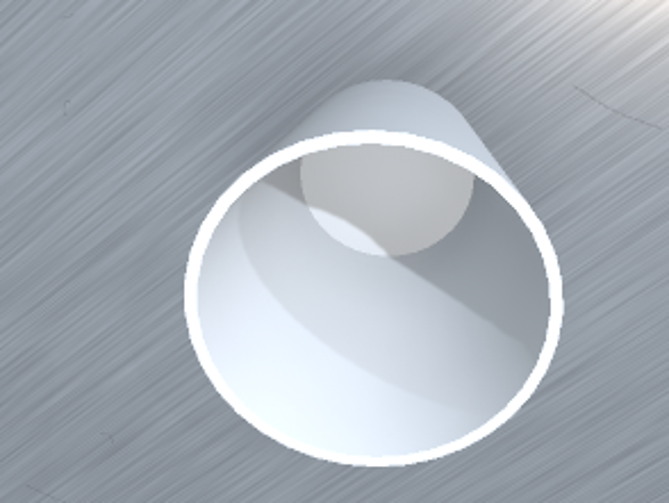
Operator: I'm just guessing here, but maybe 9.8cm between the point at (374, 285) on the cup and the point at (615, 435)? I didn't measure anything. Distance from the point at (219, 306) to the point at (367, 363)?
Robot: roughly 5.4cm
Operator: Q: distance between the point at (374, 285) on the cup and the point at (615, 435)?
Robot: roughly 11.9cm
